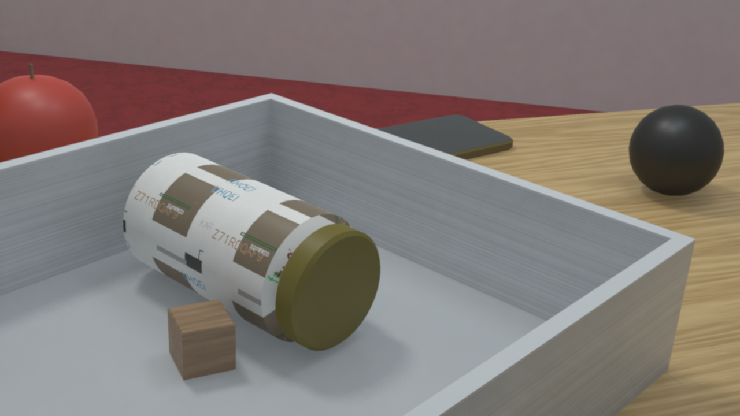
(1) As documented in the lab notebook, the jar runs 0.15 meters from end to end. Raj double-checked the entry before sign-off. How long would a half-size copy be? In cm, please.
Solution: Going by the figure you gave, it's 7.5 centimeters.
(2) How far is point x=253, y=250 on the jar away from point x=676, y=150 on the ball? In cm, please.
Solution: It comes to 35.2 centimeters.
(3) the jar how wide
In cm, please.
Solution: 6.8 centimeters
